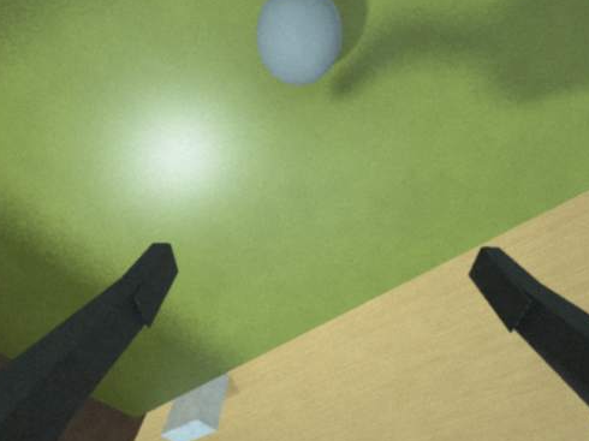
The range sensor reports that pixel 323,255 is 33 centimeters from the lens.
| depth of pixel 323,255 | 33 centimeters |
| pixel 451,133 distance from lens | 25 centimeters |
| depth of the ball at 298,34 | 17 centimeters |
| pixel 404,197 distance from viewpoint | 29 centimeters |
